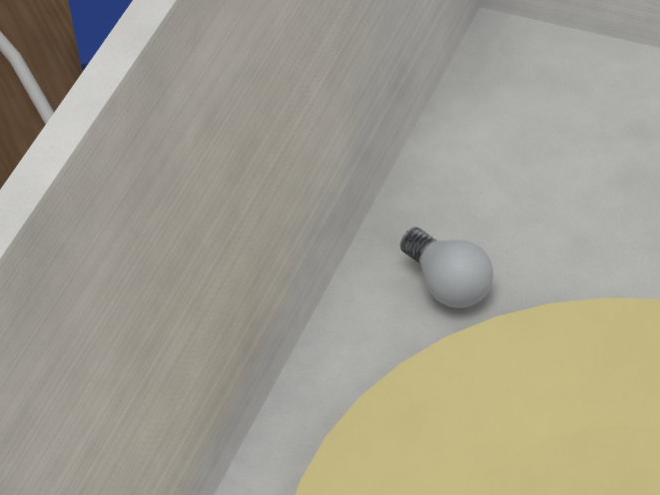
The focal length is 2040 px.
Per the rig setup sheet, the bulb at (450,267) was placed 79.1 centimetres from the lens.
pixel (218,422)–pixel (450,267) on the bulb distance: 11.5 centimetres
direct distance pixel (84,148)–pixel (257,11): 11.7 centimetres
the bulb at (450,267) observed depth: 79.1 centimetres
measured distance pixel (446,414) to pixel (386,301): 7 centimetres
